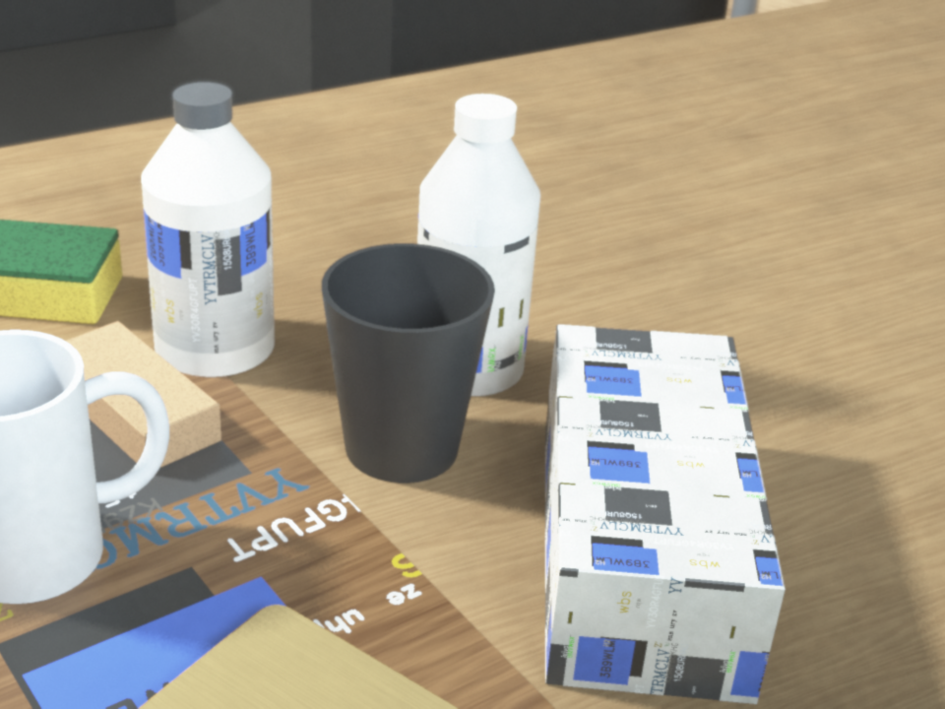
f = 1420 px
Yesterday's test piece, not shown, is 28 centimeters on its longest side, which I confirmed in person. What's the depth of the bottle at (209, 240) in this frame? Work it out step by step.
Physical size: about 15.7 cm
Edges: (200, 83), (217, 375)
Size in pixels = sqrt((217 - 200)^2 + (375 - 83)^2) = 292 px
Distance = focal length * physical size / size in pixels = 1420 * 15.7 / 292 = 76.3 cm
